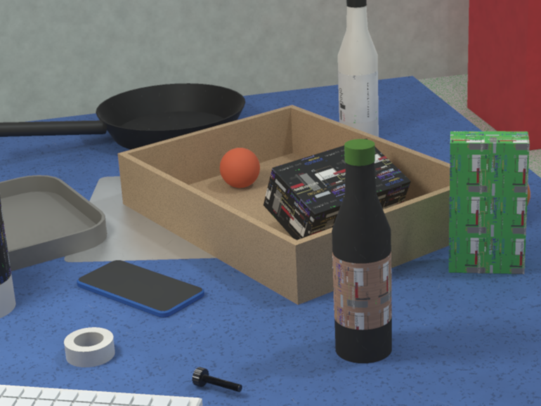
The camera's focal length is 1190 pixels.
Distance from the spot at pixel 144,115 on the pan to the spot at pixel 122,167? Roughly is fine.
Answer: around 38cm
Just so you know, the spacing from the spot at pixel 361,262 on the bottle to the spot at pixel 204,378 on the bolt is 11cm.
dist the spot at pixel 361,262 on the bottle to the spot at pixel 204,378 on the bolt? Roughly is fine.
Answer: 11cm
